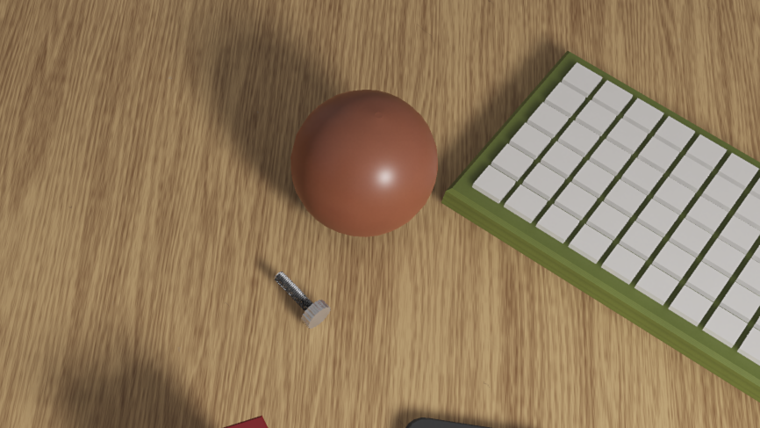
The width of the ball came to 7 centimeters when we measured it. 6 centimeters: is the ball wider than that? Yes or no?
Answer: yes
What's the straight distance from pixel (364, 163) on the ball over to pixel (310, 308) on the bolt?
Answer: 7.3 centimeters
